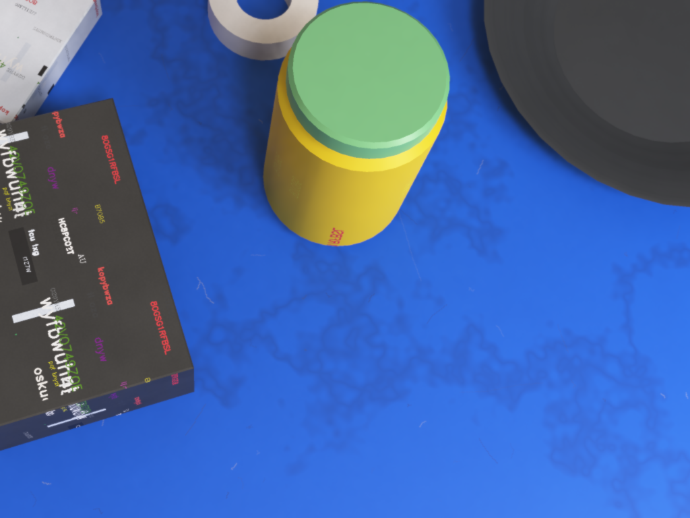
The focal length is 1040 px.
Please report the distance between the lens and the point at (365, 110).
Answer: 44.5 centimetres.
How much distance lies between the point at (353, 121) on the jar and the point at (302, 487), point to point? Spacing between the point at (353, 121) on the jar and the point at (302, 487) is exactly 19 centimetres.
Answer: 19 centimetres.
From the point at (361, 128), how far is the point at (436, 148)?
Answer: 15.2 centimetres.
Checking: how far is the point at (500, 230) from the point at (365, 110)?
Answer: 16 centimetres.
